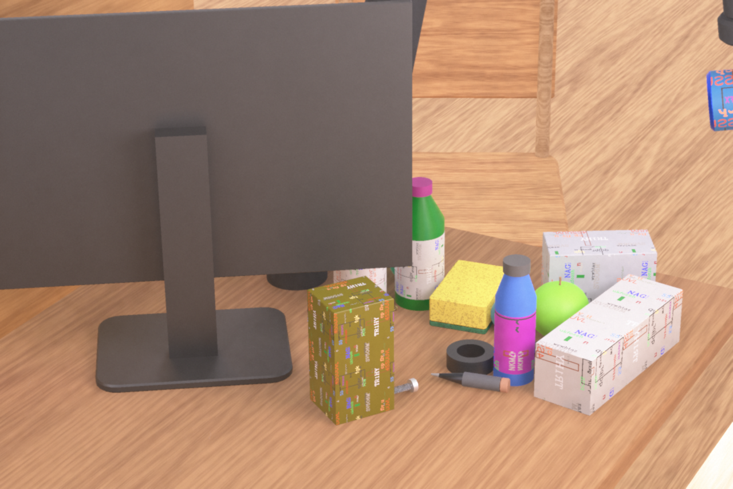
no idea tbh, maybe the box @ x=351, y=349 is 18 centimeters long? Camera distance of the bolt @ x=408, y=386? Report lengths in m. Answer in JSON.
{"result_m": 1.99}
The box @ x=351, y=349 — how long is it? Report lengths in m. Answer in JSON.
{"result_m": 0.15}
